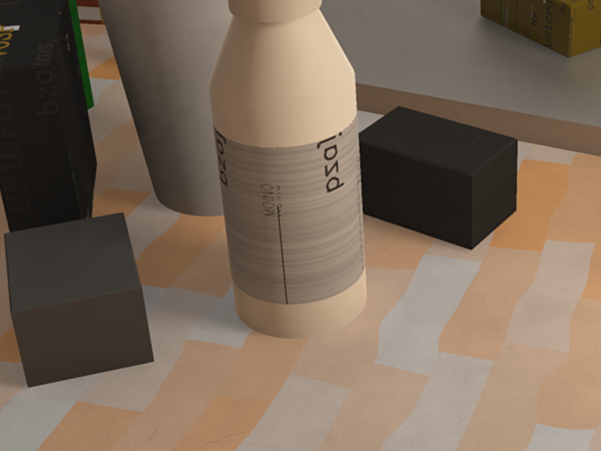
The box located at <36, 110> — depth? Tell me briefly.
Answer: 470 mm, roughly.
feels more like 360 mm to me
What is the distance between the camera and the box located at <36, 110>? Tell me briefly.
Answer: 470 mm from the camera.
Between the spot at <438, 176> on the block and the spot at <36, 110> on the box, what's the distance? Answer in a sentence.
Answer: I get 151 mm.
